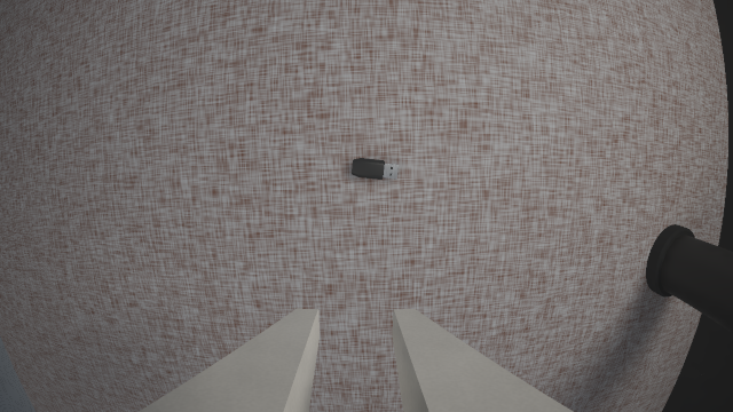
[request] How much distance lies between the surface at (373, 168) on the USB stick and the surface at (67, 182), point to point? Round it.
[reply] Approximately 14 inches.
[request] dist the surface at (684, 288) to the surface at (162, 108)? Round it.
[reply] Approximately 22 inches.
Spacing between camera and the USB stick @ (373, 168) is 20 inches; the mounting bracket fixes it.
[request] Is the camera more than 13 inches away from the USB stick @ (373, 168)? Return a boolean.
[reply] True
